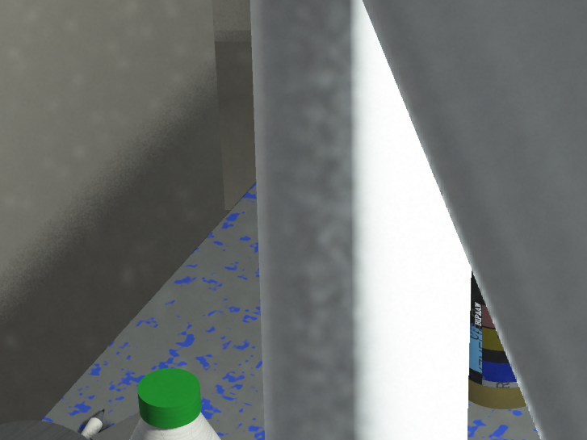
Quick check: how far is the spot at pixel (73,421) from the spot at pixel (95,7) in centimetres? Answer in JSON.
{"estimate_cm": 64.6}
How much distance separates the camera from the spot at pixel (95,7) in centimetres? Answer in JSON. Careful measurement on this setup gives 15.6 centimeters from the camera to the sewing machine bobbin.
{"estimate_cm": 221.1}
